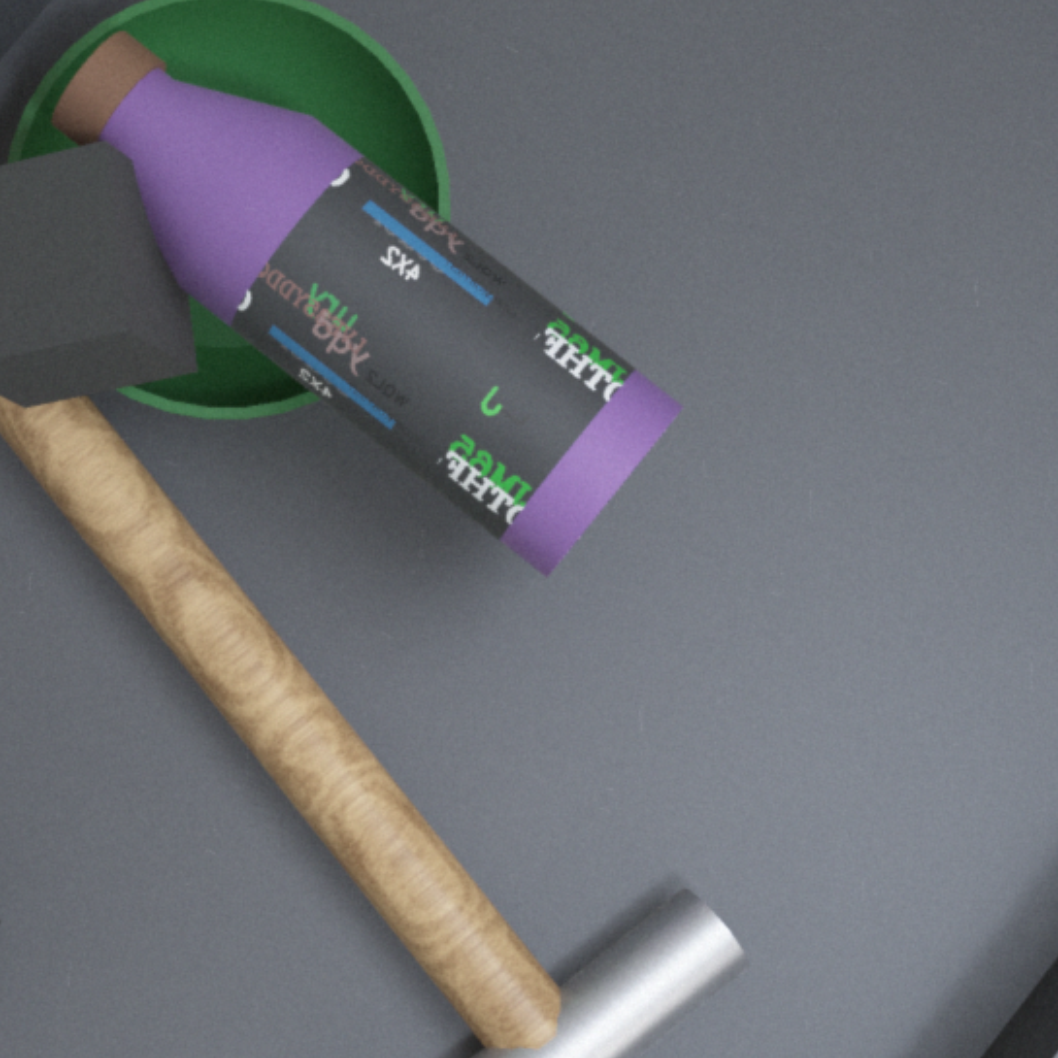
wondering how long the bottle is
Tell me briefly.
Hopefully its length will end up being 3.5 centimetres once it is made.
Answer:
17 centimetres.
